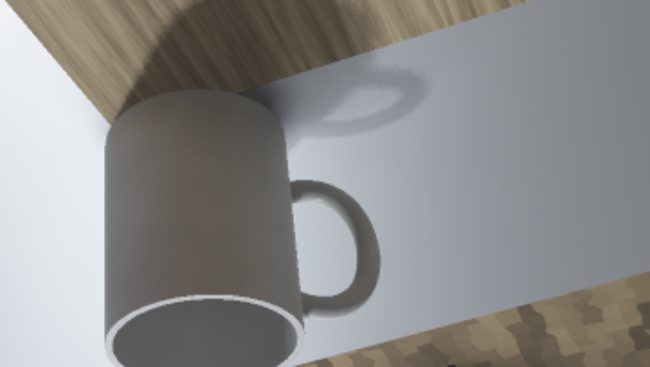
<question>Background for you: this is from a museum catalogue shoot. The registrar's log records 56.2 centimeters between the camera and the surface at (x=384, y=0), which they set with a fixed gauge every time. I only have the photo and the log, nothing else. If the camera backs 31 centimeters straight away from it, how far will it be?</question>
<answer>87.2 centimeters</answer>
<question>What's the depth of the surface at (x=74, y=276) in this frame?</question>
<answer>About 73.4 centimeters</answer>
